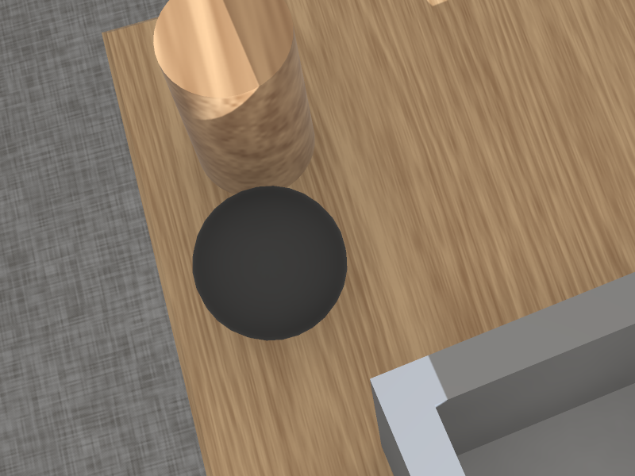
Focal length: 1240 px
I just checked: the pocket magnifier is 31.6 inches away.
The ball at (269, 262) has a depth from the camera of 12.7 inches.
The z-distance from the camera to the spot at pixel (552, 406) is 12.8 inches.
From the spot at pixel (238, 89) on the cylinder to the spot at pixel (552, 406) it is 4.6 inches.
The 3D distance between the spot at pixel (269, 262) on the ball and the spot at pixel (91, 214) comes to 37.8 inches.
